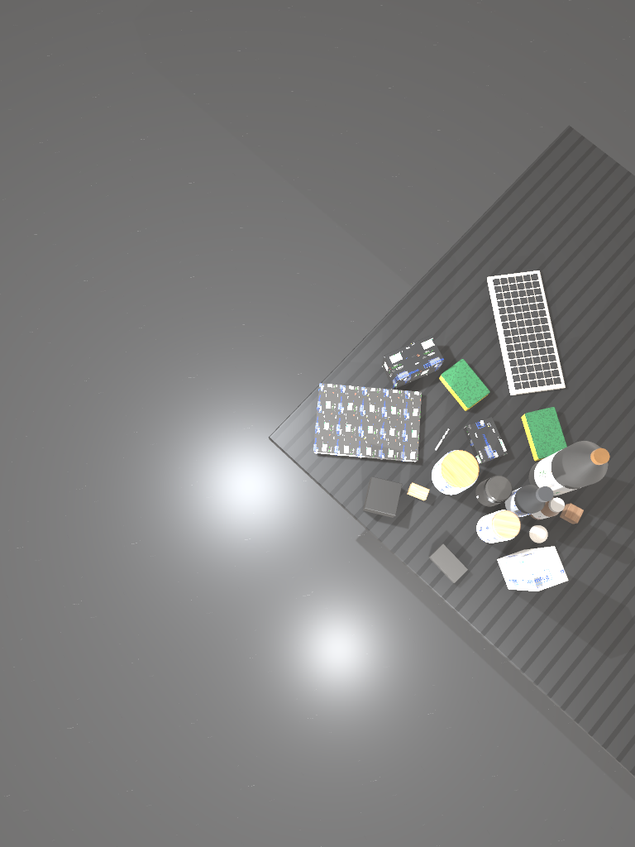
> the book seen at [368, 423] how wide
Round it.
approximately 17 centimeters
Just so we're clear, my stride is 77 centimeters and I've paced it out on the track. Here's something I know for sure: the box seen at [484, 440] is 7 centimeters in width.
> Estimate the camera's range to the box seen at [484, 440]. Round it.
approximately 161 centimeters
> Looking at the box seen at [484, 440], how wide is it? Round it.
7 centimeters
